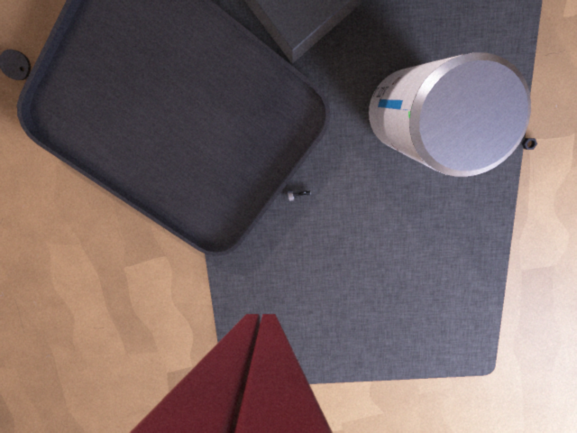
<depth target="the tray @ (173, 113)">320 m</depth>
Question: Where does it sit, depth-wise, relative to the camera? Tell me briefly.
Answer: 320 m can't be right. It looks like about 316mm.

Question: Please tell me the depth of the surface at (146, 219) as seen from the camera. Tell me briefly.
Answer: Looks like 349mm.

